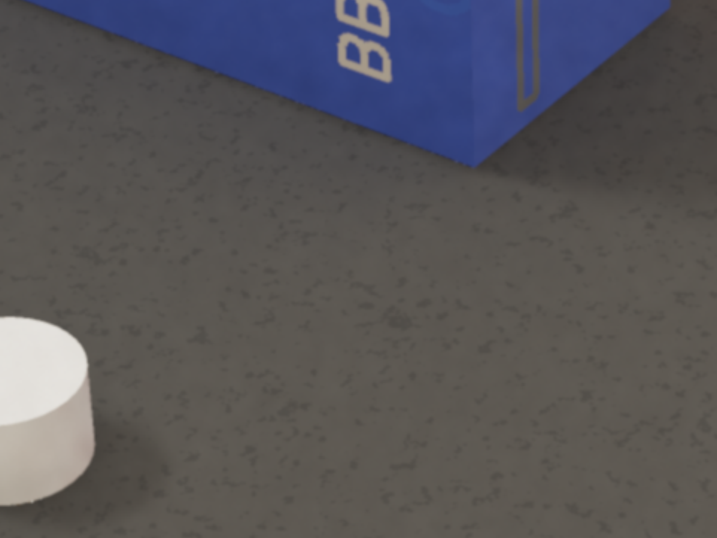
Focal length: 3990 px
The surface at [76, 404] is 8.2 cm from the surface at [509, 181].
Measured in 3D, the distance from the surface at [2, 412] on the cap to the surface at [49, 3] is 11.1 cm.
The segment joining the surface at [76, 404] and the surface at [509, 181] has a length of 8.2 cm.
